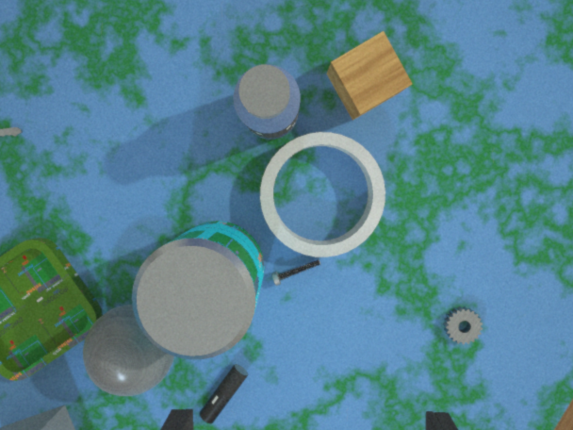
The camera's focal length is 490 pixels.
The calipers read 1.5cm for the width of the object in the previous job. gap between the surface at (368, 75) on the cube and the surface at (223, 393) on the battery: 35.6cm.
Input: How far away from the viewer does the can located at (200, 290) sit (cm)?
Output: 37.9
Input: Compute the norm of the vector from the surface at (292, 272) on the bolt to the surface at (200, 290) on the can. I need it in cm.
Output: 15.5
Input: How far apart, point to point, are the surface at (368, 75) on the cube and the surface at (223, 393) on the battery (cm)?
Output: 35.6
